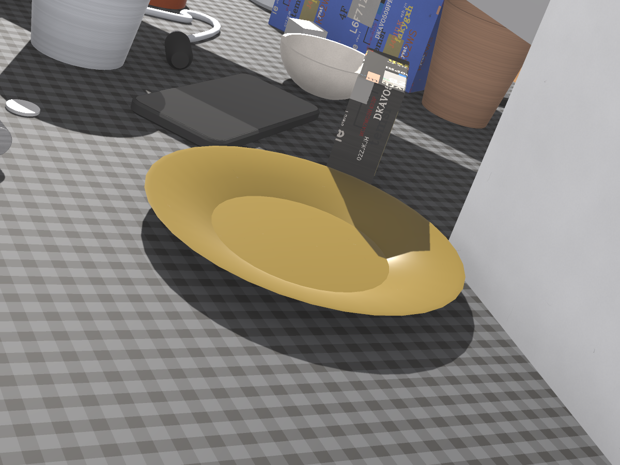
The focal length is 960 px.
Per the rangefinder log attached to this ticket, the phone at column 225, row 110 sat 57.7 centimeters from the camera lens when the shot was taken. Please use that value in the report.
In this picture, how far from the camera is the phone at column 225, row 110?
57.7 centimeters
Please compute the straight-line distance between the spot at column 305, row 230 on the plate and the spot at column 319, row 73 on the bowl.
21.9 centimeters
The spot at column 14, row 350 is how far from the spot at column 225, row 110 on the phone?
28.1 centimeters
